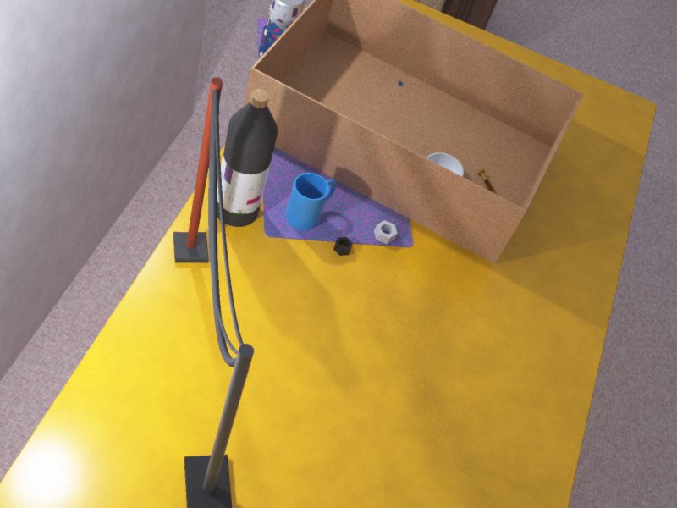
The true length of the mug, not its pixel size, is 0.11 metres.
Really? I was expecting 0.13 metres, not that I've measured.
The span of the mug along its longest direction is 0.11 metres.
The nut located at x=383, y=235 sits 1.86 metres from the camera.
